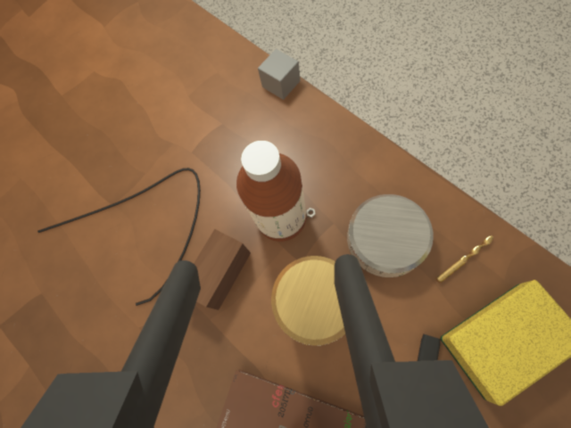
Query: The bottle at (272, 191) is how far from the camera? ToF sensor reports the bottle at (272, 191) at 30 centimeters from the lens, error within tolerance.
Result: 30 centimeters
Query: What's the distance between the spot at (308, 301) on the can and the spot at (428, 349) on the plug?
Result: approx. 16.7 centimeters
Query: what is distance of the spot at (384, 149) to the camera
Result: approx. 43.8 centimeters
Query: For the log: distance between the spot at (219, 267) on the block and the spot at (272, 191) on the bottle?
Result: approx. 11.3 centimeters
